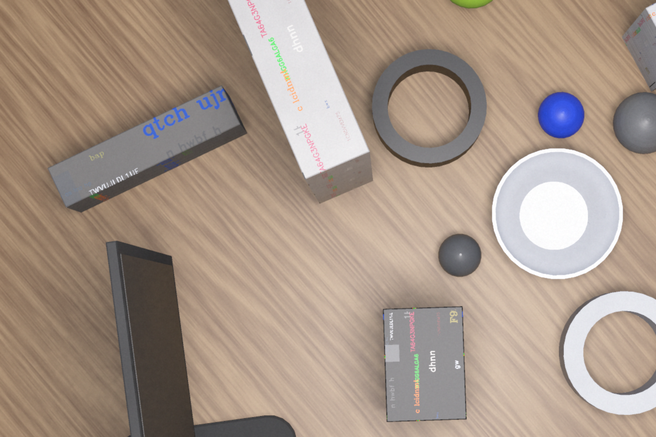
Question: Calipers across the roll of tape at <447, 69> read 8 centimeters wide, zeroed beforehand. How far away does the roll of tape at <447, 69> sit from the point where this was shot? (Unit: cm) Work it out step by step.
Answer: Physical size ≈ 8.0 cm (as stated)
Edges: (372, 108), (486, 108)
Size in the image = 486 − 372 = 114 px
Focal length ≈ 1840 px
Depth = focal length × physical size / size in the image = 1840 × 8.0 / 114 = 129.1 cm
